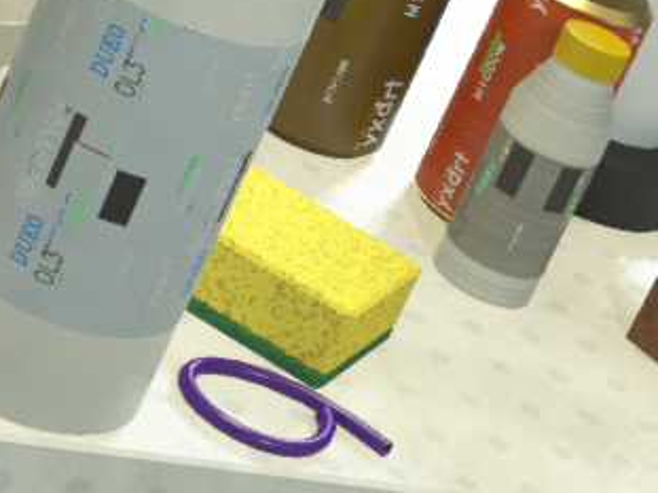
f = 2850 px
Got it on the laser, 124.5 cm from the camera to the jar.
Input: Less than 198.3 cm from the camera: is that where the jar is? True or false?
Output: True
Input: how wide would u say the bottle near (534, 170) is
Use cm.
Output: 4.5
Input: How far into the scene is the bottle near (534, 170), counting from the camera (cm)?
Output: 118.7
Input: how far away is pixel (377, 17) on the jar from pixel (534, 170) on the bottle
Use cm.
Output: 10.9
